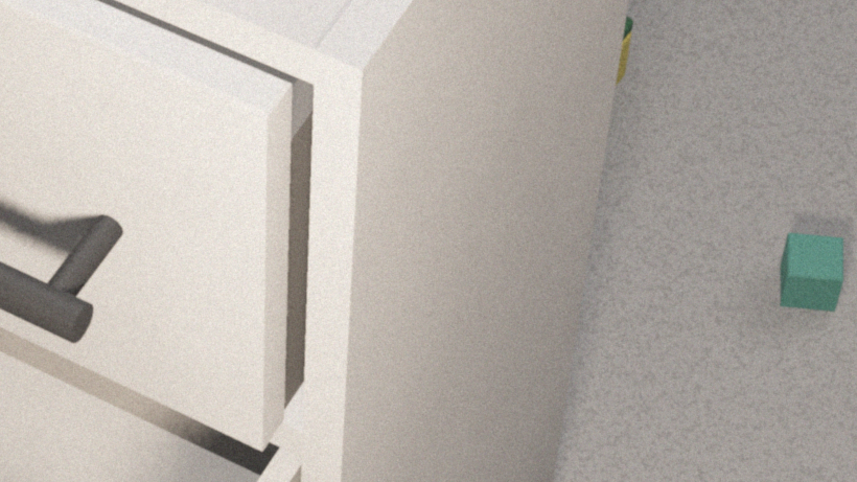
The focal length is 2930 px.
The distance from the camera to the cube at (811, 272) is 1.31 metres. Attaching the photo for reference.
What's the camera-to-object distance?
1.31 metres
